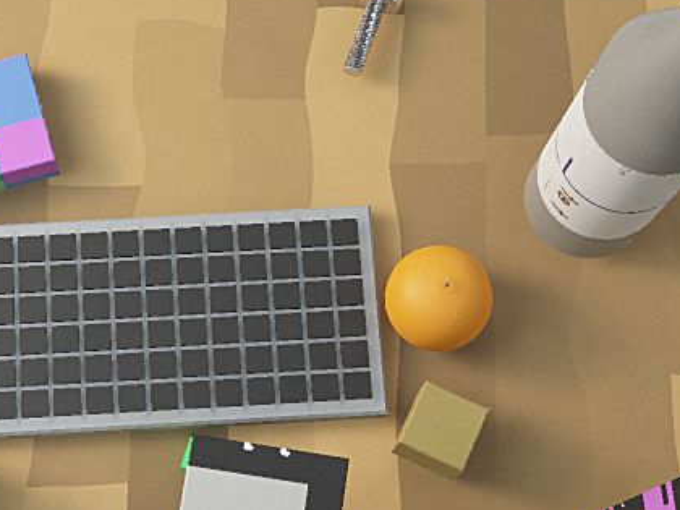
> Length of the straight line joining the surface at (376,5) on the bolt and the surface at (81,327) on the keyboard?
10.9 in.
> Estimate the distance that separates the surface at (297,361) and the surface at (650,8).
13.1 in.
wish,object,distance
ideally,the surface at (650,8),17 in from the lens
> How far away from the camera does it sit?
37.2 in.
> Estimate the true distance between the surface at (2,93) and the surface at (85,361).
6.9 in.
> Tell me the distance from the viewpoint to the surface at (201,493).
25.1 in.
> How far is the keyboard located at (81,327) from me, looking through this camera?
33 in.
